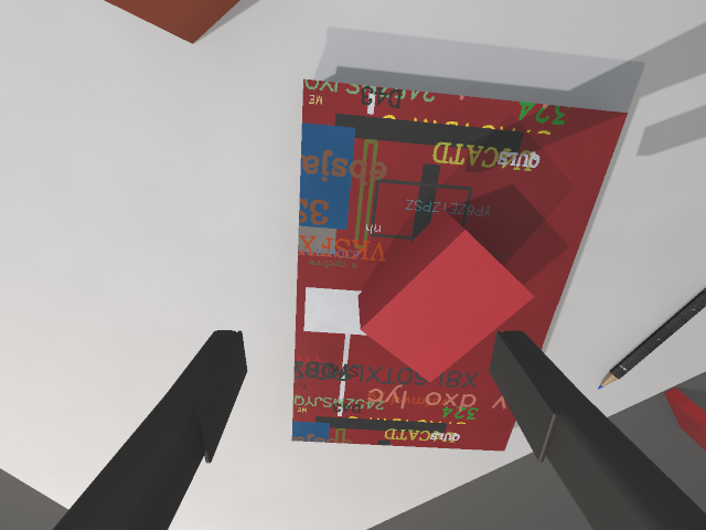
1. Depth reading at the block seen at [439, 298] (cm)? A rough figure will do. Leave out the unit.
17
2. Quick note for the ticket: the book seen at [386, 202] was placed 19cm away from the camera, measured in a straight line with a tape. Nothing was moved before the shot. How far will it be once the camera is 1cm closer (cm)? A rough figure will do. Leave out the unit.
18
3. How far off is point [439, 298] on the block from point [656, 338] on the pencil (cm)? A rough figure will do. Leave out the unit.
19
